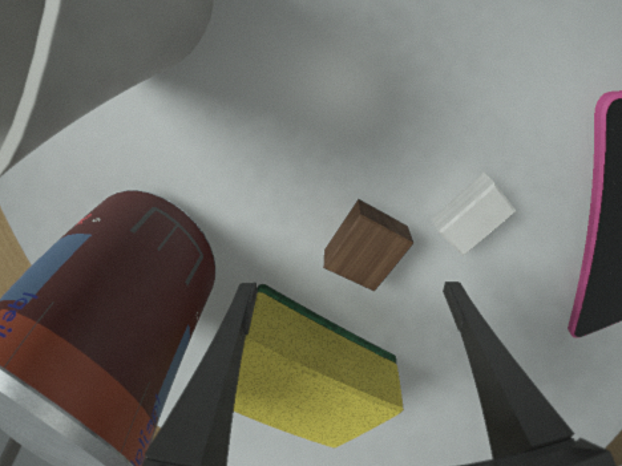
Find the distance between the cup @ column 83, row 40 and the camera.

4.1 cm.

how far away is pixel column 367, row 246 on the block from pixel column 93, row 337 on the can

10.4 cm.

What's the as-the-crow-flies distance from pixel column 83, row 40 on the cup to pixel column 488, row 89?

13.2 cm.

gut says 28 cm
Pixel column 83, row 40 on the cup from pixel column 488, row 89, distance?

13.2 cm.

